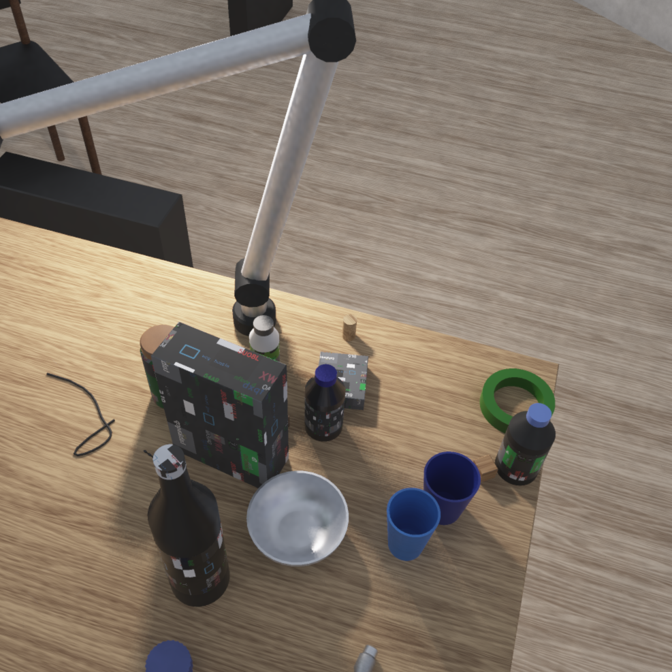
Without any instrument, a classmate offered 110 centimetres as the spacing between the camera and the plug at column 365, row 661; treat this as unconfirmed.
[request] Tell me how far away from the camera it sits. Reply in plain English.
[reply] I'd say 88.3 centimetres.
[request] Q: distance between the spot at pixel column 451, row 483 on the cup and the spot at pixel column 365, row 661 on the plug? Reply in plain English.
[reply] approx 26.5 centimetres
